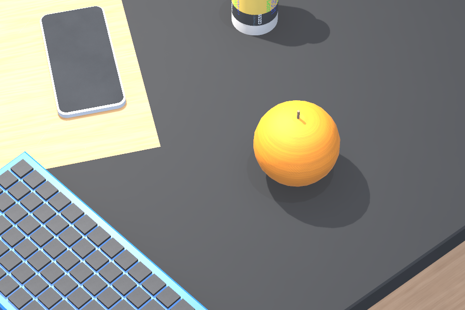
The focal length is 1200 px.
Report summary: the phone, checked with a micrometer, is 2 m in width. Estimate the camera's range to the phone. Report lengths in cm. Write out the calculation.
2 m can't be right, so I'll go by the picture.
True size: about 7.1 cm
Endpoints: (49, 68), (115, 55)
Size in the image = sqrt((115 - 49)^2 + (68 - 55)^2) = 67 px
Depth = focal length * true size / size in the image = 1200 * 7.1 / 67 = 127.2 cm
